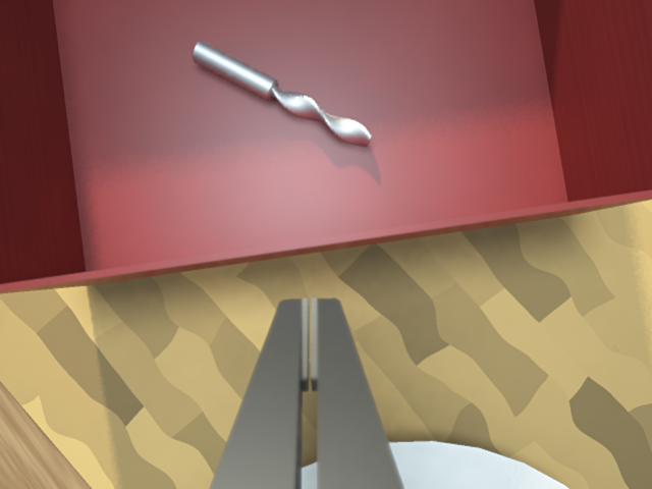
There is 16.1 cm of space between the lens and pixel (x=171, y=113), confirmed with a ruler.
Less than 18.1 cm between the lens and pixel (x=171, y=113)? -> yes
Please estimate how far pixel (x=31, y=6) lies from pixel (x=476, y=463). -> The Euclidean distance from pixel (x=31, y=6) to pixel (x=476, y=463) measures 20.7 cm.
